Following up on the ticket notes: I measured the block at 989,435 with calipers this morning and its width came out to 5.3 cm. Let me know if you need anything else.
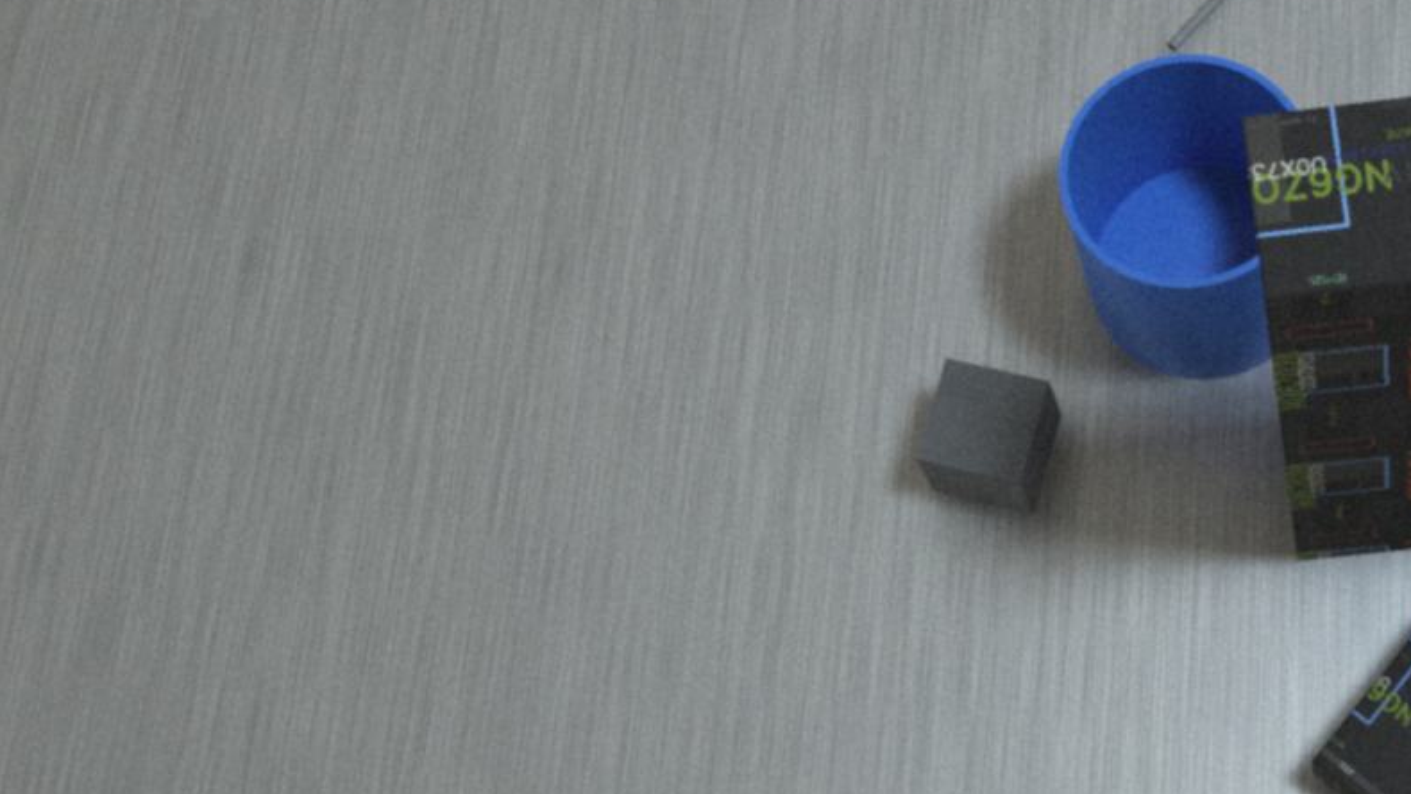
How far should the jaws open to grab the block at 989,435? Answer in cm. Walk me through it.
Actual size: about 5.3 cm (from the question)
There's nothing to calculate: the width is 5.3 cm.
